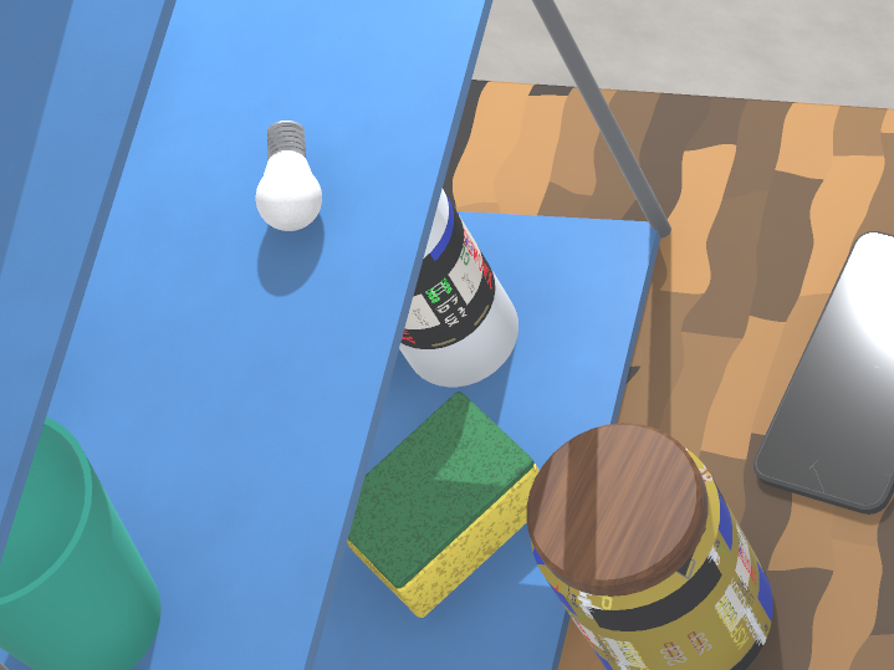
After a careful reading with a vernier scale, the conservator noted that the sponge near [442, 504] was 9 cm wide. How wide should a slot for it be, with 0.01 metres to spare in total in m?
Going by the figure you gave, it's 0.1 metres.
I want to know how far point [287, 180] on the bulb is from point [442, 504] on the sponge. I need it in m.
It comes to 0.25 metres.
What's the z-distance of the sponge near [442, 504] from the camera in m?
It's 1.72 metres away.
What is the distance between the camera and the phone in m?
That's 1.72 metres.
